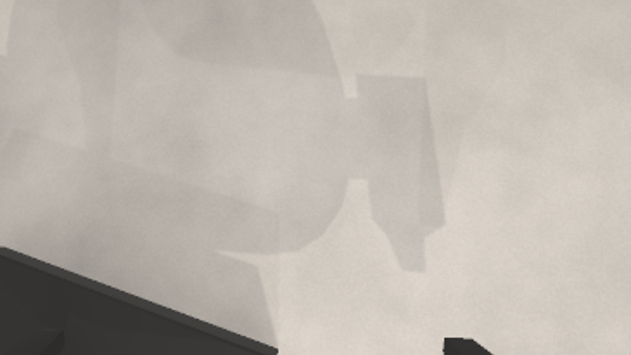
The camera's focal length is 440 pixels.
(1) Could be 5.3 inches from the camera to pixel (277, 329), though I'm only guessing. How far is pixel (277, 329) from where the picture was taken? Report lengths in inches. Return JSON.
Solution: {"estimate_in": 5.7}
